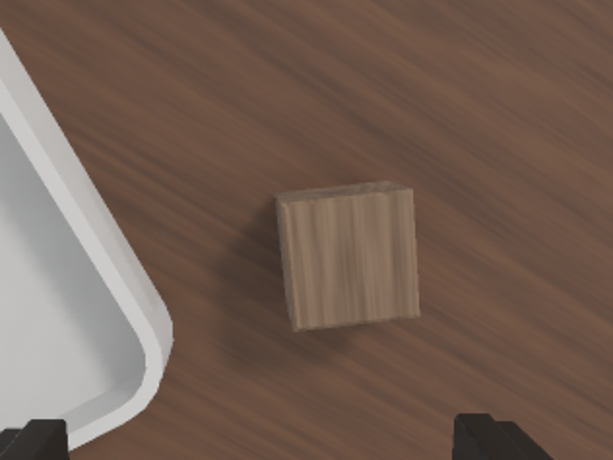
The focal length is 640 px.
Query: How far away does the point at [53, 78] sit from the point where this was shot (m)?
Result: Roughly 0.218 m from the viewpoint.
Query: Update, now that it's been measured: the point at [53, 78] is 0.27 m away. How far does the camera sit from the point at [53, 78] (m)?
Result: 0.27 m, as you mentioned.
